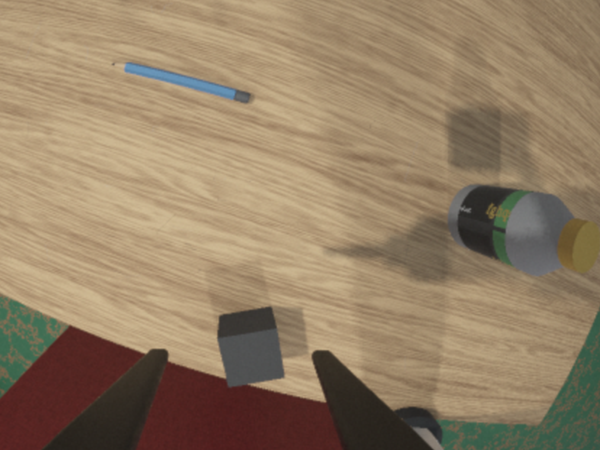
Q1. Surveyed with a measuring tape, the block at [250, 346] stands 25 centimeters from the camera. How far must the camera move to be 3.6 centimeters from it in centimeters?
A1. That comes to 21.4 centimeters.

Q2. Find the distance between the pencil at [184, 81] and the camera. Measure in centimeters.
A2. That's 24.5 centimeters.

